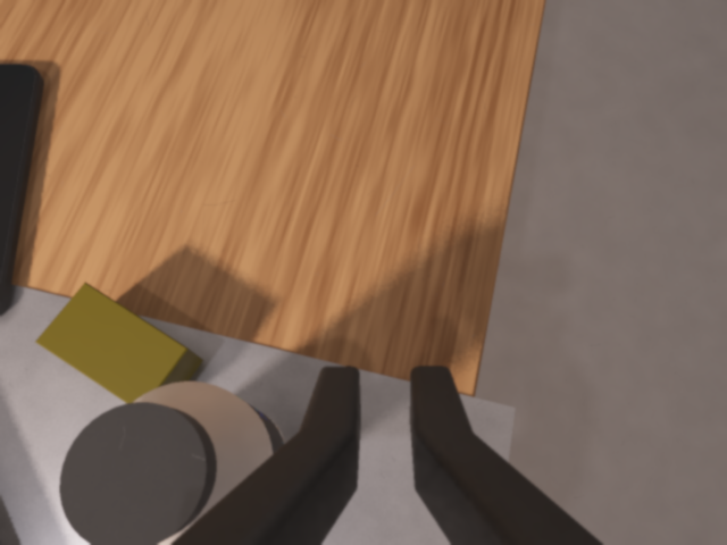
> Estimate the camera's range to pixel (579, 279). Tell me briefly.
Pixel (579, 279) sits about 1.272 m away.
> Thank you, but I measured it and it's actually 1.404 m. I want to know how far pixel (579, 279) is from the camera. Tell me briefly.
That's 1.404 m.
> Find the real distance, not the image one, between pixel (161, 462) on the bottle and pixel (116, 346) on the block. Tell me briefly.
0.142 m
